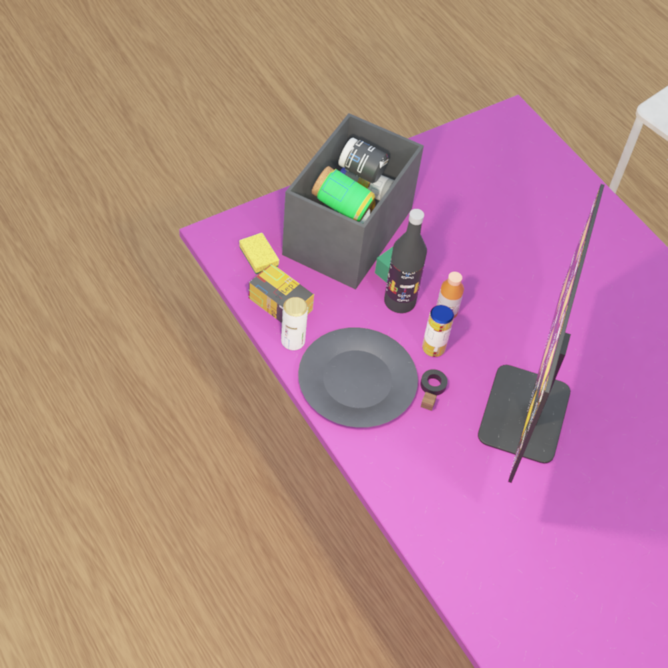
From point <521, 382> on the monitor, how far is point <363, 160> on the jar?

Around 0.62 m

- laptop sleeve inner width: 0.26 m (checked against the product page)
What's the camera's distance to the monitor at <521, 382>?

Around 2.51 m

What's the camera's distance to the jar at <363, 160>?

Around 2.61 m

